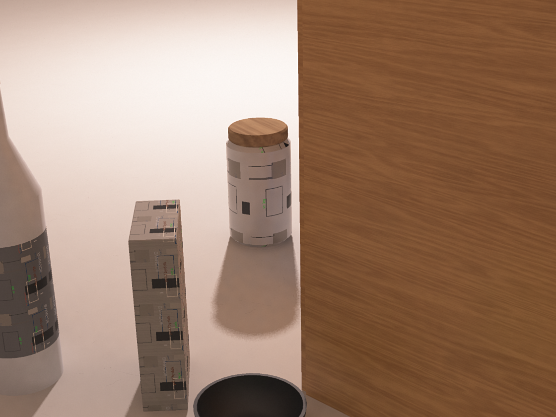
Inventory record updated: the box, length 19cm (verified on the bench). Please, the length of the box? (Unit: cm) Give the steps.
Physical span = 19.0 cm, as given
There's nothing to calculate: the length is 19.0 cm.
